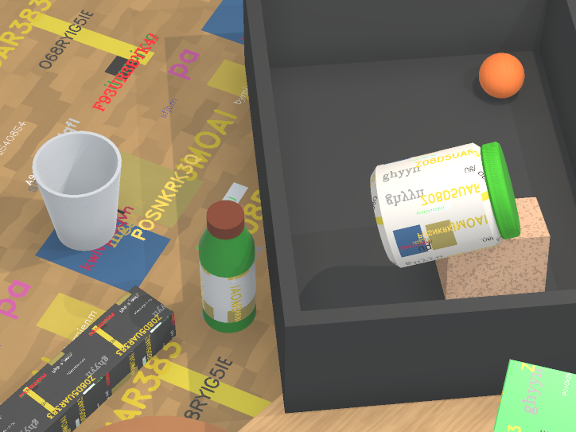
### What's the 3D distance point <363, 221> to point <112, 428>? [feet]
1 foot

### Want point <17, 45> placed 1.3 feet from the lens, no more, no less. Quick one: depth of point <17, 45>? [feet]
5.2 feet

